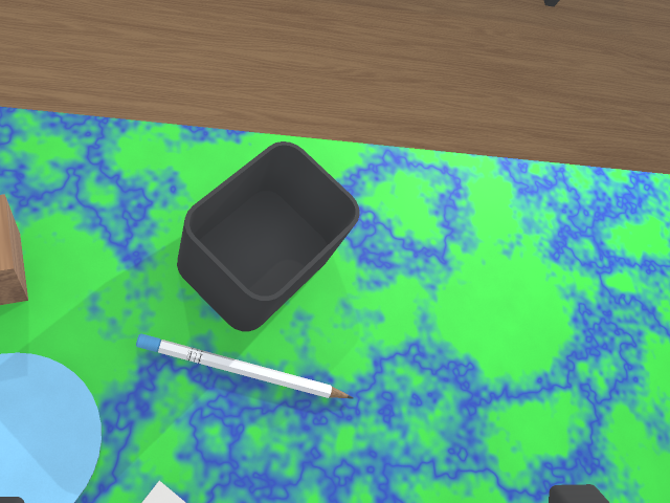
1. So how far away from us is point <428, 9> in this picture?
1.977 m
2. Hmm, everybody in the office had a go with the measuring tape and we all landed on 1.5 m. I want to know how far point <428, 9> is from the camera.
1.5 m
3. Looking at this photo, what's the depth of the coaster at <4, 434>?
0.25 m
